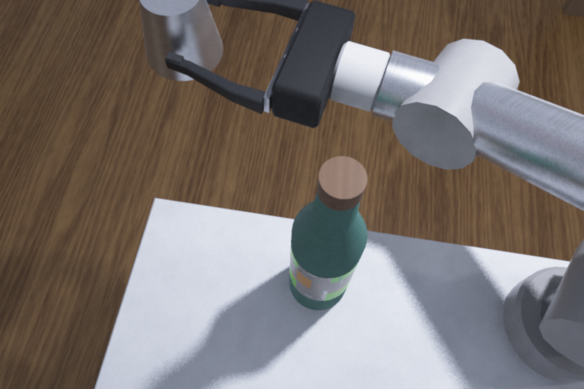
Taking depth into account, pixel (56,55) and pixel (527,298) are 1.803 metres apart.
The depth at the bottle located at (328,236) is 0.34 metres.
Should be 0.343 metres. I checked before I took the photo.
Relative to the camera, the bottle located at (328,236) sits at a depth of 0.343 metres.
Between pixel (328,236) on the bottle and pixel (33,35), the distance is 1.894 metres.
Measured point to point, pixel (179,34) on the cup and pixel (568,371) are 0.476 metres apart.
